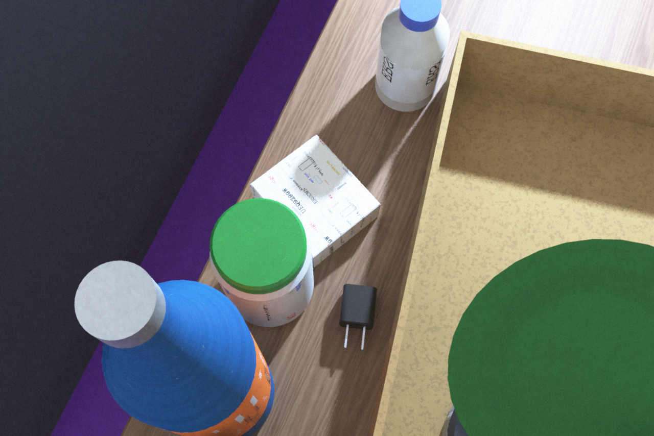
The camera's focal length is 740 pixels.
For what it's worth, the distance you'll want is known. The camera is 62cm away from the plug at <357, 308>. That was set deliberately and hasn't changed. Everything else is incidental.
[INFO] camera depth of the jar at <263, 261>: 53cm
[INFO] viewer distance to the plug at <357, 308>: 62cm
